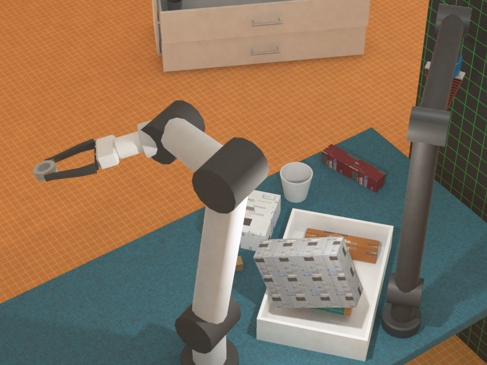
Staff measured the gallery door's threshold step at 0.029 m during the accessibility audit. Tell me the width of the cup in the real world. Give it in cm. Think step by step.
Distance from the camera: about 294.4 cm
Edge pixels: (281, 182), (310, 182)
Span in the image = 310 - 281 = 29 px
Focal length: about 1120 px
Real span = distance from the camera * span in the image / focal length = 294.4 * 29 / 1120 = 7.6 cm
